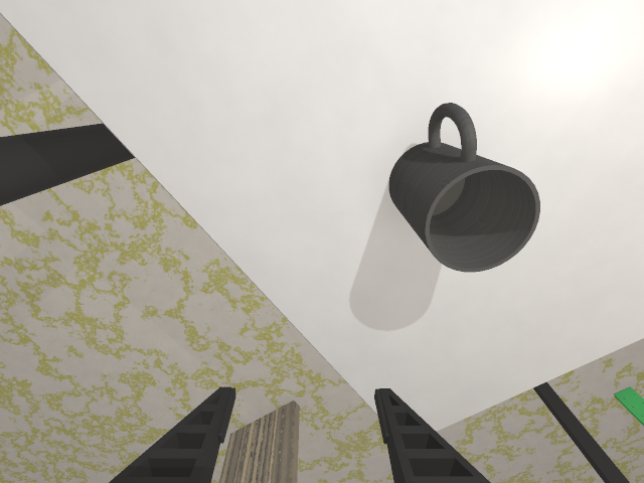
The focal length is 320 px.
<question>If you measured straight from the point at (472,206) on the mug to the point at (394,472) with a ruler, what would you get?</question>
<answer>About 0.243 m.</answer>
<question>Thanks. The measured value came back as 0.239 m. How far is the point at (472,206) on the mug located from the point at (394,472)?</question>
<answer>It comes to 0.239 m.</answer>
